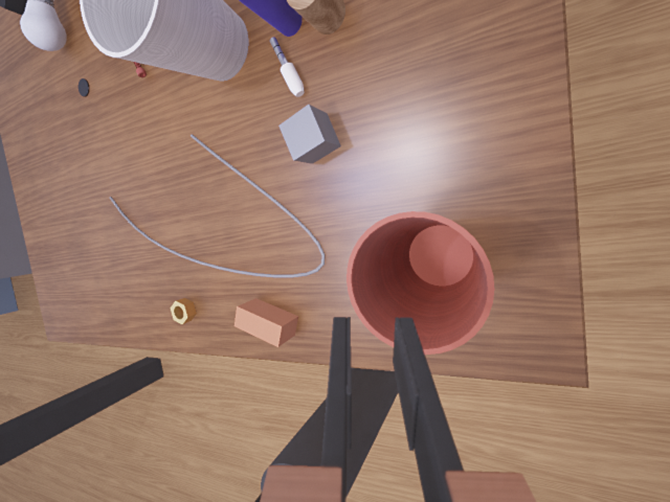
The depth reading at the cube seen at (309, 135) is 0.267 metres.
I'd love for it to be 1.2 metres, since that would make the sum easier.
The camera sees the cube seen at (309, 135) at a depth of 0.267 metres.
